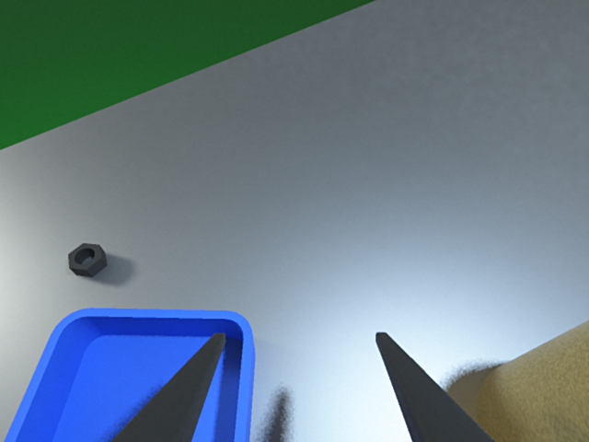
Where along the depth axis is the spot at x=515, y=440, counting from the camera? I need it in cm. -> 15.4 cm.
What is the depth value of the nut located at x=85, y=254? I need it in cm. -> 23.1 cm.
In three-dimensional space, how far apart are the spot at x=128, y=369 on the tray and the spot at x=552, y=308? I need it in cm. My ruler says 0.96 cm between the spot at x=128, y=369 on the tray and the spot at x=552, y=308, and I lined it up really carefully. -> I think there's been a mix-up: it looks like 26.6 cm, not 0.96 cm.
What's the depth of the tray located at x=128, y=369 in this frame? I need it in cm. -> 18.9 cm.
